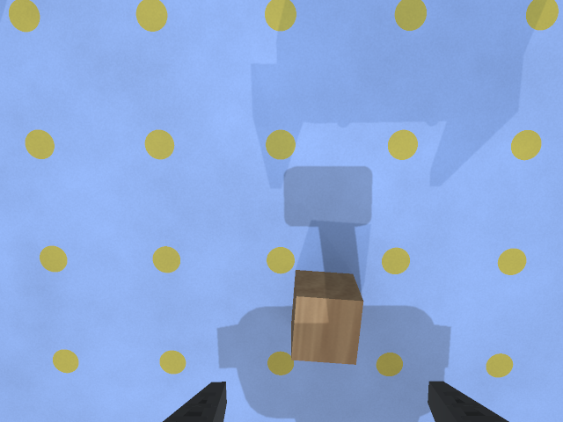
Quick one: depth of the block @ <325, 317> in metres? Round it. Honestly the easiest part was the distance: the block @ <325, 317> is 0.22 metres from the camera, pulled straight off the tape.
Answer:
0.22 metres
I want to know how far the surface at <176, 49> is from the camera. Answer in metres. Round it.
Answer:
0.23 metres
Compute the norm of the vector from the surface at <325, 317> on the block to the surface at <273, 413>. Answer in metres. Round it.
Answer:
0.1 metres
